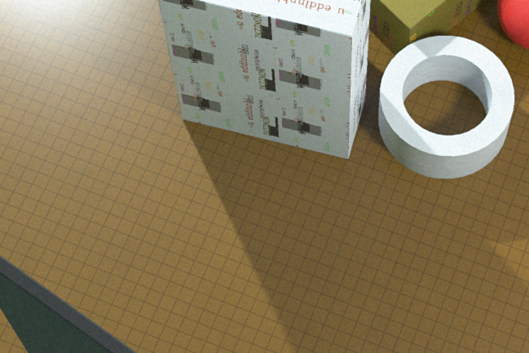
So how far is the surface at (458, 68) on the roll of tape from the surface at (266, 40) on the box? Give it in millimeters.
232 mm.
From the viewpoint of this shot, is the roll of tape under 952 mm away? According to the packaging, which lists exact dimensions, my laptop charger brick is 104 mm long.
No.
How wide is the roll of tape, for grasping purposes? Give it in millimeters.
111 mm.
